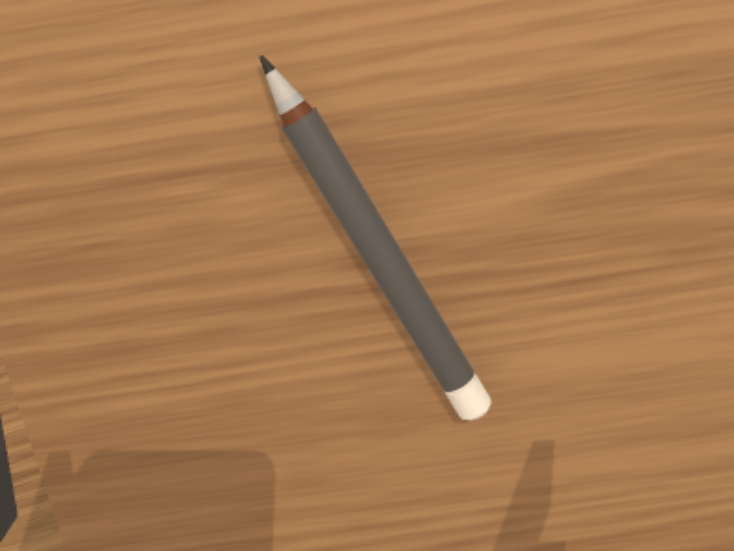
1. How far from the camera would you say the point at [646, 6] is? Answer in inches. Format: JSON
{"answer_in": 6.2}
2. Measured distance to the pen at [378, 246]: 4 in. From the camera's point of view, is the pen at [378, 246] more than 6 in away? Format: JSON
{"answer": false}
